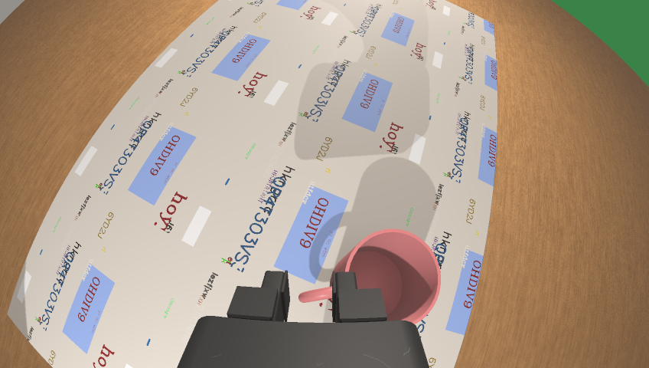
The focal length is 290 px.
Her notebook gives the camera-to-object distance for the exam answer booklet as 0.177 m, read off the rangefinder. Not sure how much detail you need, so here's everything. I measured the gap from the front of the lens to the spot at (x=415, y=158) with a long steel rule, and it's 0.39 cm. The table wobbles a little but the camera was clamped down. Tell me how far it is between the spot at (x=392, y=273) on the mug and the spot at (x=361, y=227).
0.065 m
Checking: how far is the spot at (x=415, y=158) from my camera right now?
I think there's been a mix-up: it looks like 0.388 m, not 0.39 cm.
